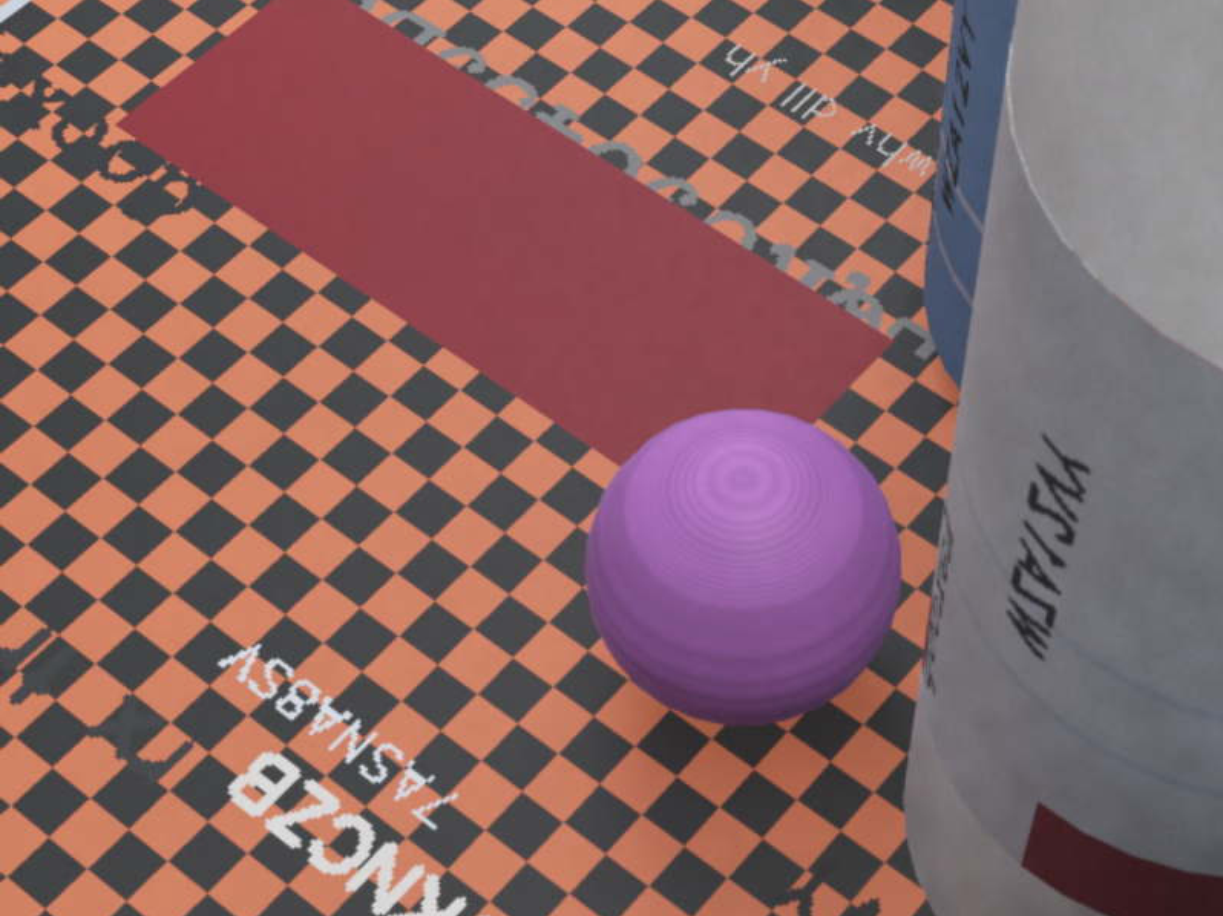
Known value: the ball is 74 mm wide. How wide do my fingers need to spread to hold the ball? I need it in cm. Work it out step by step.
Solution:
True span ≈ 7.4 cm (given)
So the width is 7.4 cm.
